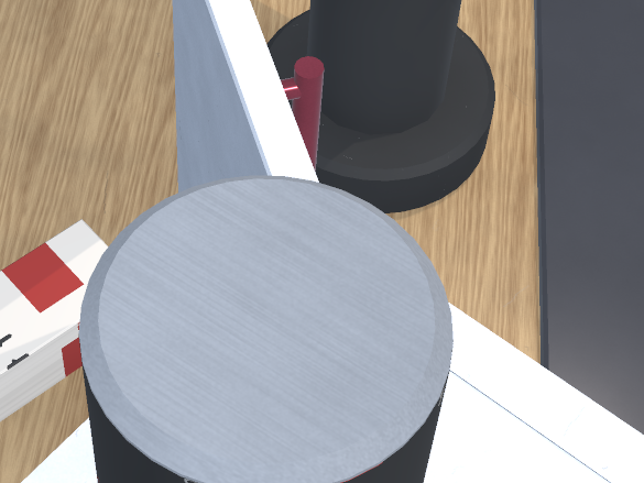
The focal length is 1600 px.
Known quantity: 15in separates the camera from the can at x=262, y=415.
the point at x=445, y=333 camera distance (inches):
15.8
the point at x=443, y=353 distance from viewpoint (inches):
15.6
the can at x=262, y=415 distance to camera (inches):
15
